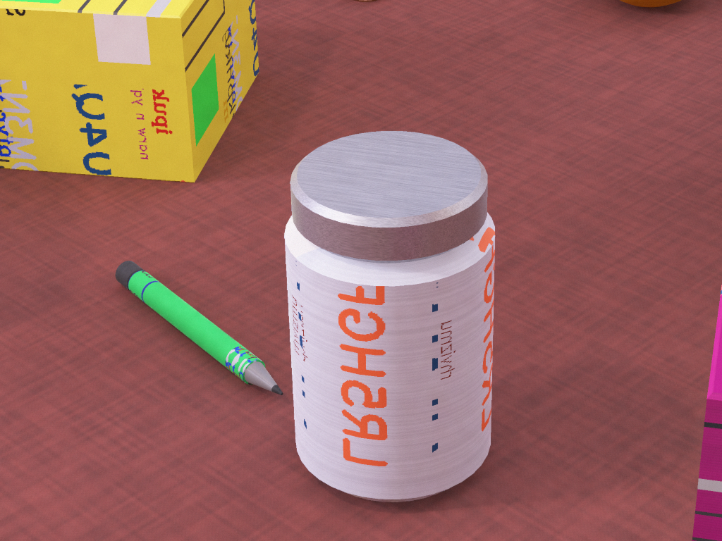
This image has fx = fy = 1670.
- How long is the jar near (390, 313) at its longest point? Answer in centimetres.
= 11.5
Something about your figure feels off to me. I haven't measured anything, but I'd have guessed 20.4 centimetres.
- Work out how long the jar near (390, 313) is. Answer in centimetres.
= 11.5
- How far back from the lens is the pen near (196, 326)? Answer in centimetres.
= 60.3
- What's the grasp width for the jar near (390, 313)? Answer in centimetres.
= 6.2
